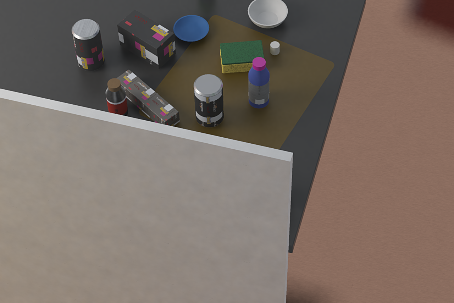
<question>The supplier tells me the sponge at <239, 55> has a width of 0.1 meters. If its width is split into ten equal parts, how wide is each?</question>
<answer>0.01 meters</answer>
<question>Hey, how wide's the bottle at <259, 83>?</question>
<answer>0.06 meters</answer>
